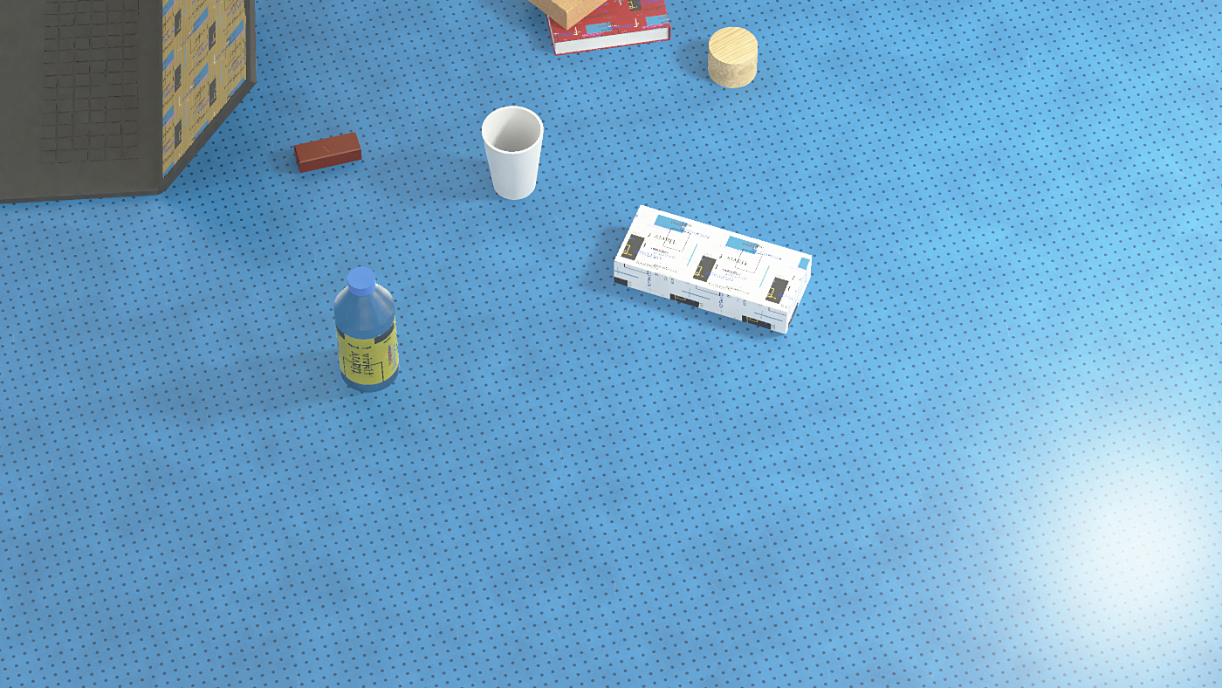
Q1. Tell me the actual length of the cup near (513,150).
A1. close to 0.11m

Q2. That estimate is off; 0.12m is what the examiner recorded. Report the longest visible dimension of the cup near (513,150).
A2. The stated value is 0.12m.

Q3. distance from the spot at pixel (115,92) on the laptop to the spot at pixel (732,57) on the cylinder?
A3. It comes to 0.82m.

